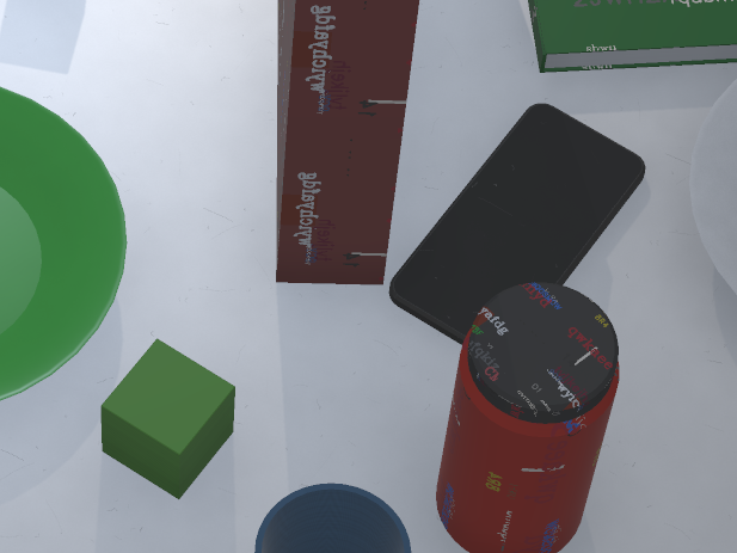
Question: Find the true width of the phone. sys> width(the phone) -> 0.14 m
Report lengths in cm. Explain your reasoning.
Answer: True span = 14.0 cm (given)
No estimate is needed, so the answer is 14.0 cm.
